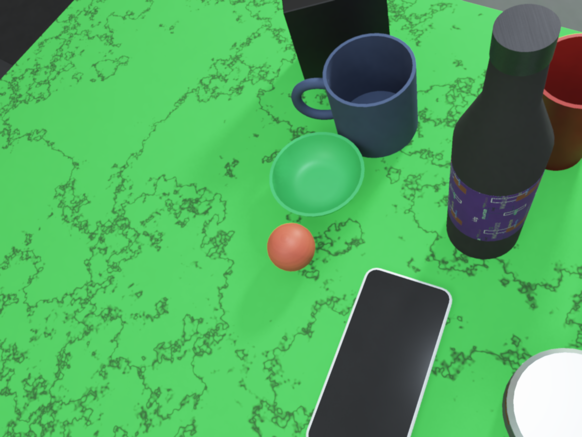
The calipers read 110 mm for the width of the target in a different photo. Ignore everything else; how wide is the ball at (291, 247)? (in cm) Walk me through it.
Distance ≈ 44.7 cm
Opposite edges: (267, 247), (315, 247)
Size in pixels = 315 - 267 = 48 px
Focal length ≈ 520 px
True size = distance * size in pixels / focal length = 44.7 * 48 / 520 = 4.1 cm
